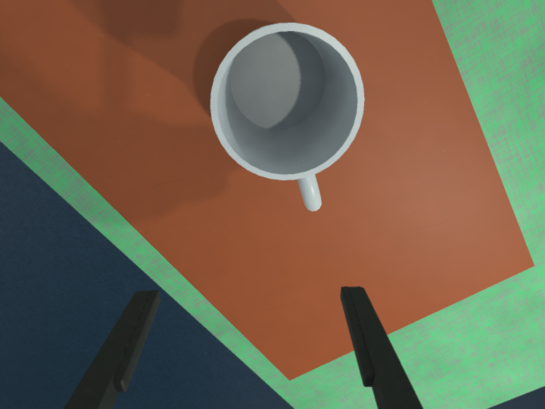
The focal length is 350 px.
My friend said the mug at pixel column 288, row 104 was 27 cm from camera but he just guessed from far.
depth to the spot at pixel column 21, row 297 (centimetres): 130
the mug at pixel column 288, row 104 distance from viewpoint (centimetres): 23
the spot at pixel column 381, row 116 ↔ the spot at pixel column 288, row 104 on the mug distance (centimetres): 7
